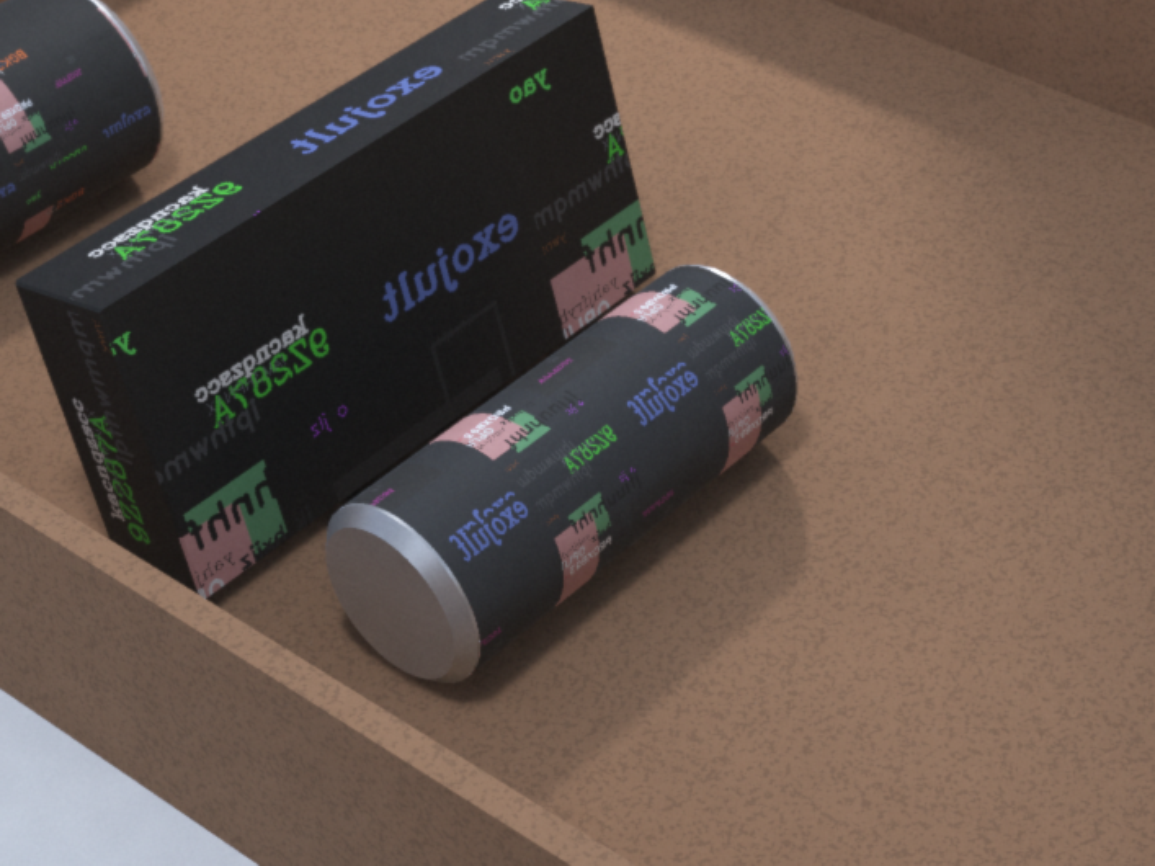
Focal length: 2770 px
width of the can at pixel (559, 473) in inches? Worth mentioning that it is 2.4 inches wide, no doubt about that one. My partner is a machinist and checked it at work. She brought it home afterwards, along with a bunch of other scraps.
2.4 inches wide.
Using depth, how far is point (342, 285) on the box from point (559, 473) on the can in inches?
It comes to 4 inches.
